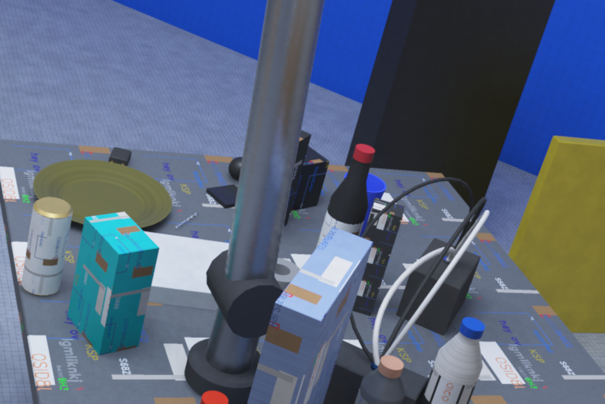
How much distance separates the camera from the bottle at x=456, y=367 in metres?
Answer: 1.44
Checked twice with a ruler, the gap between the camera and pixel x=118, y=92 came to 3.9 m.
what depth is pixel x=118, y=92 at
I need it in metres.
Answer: 3.9
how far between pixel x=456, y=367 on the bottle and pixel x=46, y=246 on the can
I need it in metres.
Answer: 0.57
